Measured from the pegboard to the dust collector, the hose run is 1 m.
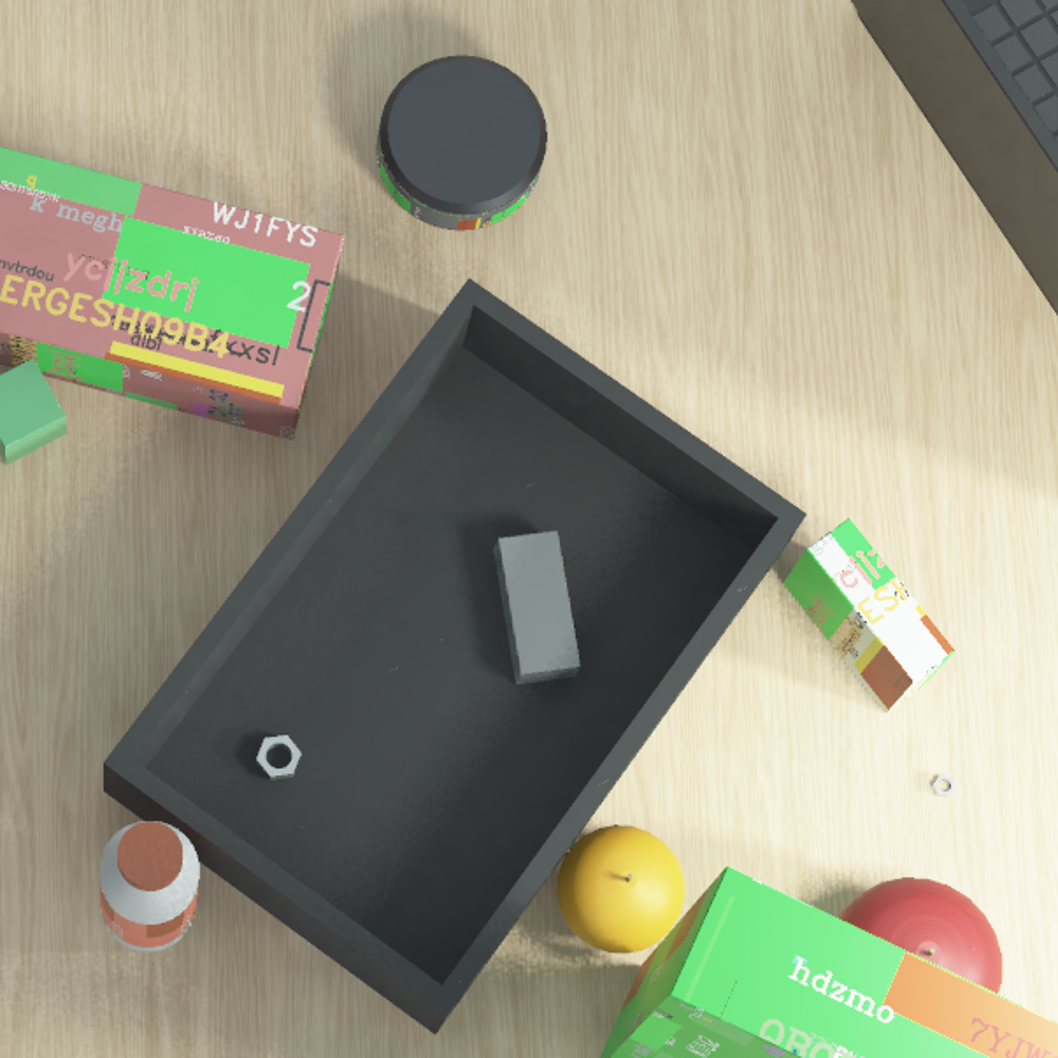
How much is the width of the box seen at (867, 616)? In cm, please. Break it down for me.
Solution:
Distance from the camera ≈ 200.0 cm
Opposite edges: (812, 546), (923, 685)
Size in the image = √((923 − 812)² + (685 − 546)²) = 178 px
Focal length ≈ 4170 px
Physical size = distance from the camera × size in the image ÷ focal length = 200.0 × 178 ÷ 4170 = 8.5 cm
